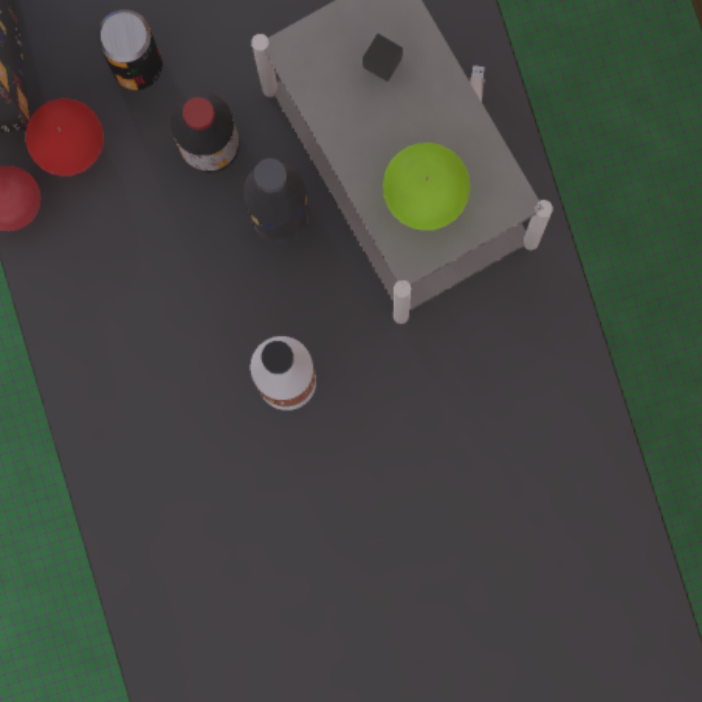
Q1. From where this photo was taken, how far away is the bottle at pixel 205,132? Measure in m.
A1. The camera is 2.38 m from the bottle at pixel 205,132.

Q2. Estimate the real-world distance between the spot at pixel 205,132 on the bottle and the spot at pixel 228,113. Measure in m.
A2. Roughly 0.04 m.

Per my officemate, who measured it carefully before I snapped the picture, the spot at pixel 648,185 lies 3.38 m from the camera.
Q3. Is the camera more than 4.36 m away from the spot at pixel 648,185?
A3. No

